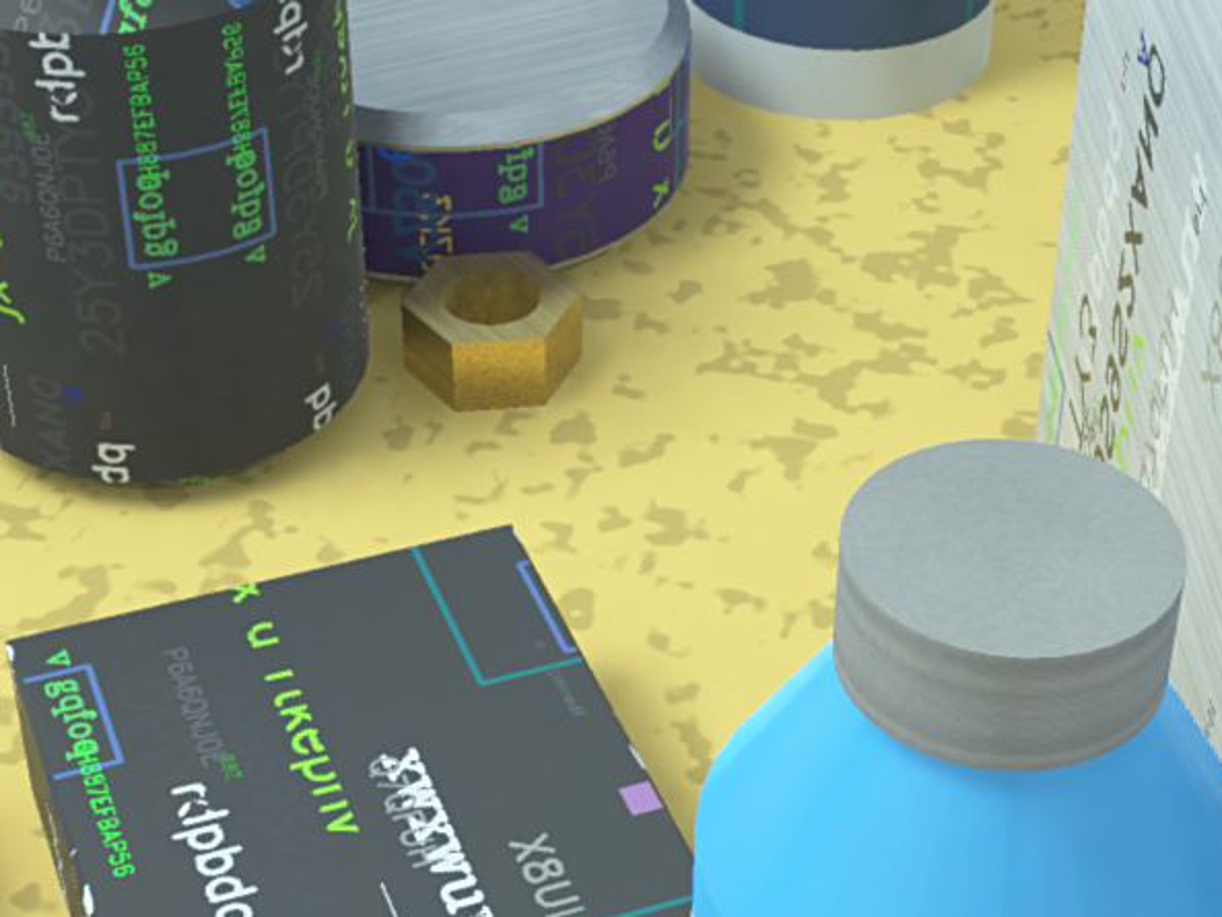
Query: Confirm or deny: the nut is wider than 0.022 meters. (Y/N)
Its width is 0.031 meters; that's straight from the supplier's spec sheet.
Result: Y
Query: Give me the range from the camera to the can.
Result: ~0.492 meters
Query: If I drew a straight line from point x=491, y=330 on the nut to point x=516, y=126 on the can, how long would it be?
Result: ~0.04 meters
